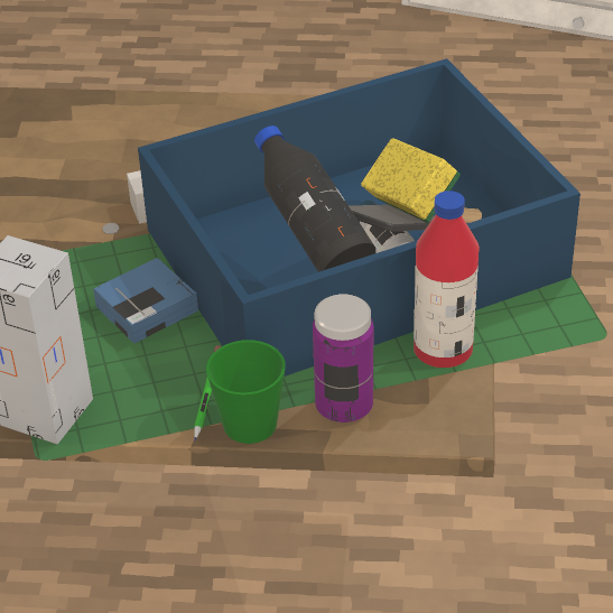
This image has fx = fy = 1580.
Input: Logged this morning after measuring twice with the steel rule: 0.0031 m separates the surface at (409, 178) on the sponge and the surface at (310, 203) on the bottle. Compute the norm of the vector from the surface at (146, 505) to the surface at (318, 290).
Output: ~1.06 m
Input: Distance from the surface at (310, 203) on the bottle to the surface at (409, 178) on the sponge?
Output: That 0.0031 m doesn't fit this picture. I'd estimate 0.15 m.
